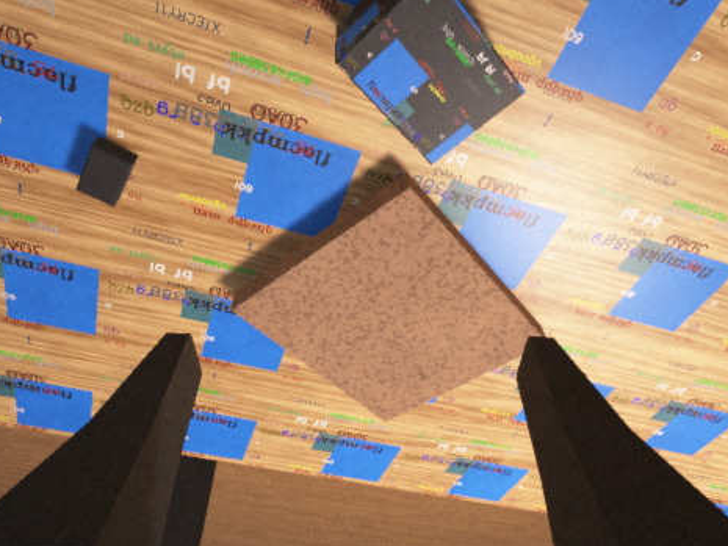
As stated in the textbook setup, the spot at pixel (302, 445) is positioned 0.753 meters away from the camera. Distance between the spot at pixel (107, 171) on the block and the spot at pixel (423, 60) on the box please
Around 0.285 meters
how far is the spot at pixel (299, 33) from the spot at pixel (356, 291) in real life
Around 0.244 meters
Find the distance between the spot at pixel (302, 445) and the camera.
0.753 meters
